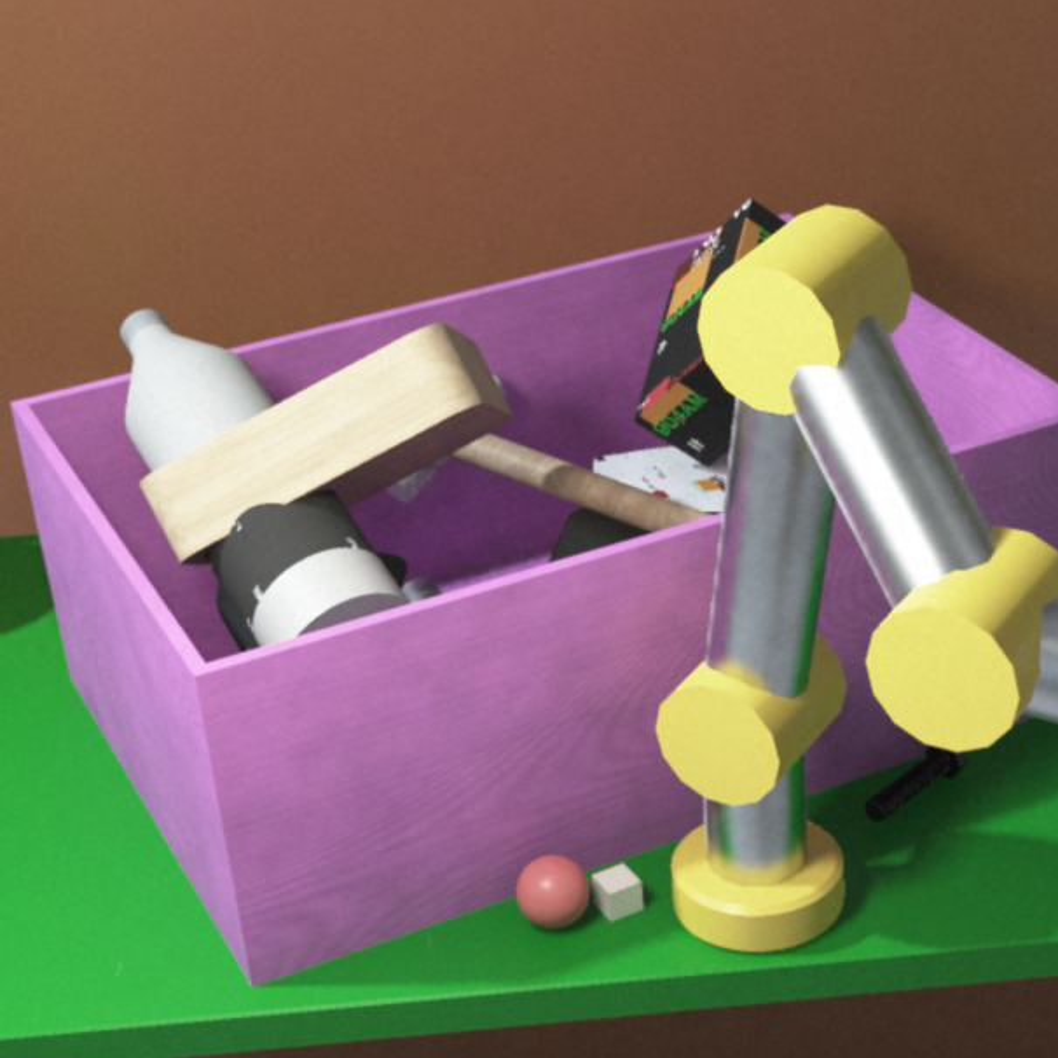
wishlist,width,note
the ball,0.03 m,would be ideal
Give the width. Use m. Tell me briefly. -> Around 0.04 m across.
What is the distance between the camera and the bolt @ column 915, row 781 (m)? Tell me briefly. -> Somewhere near 1.54 m.
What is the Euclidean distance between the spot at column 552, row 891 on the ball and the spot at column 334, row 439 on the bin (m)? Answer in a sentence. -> It's about 0.3 m.
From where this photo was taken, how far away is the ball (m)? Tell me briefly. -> About 1.43 m from the camera.
